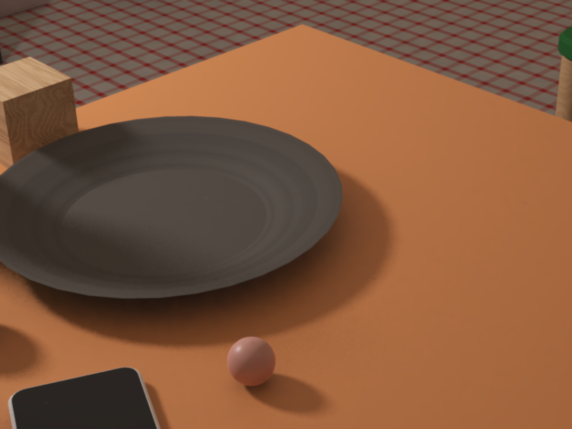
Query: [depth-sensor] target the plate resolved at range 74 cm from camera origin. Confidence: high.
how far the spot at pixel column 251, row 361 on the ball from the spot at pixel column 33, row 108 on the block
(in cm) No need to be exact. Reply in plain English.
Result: Straight line: 31 cm.
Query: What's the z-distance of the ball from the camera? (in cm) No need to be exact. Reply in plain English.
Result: 57 cm from the camera.
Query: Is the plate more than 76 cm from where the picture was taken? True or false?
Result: false
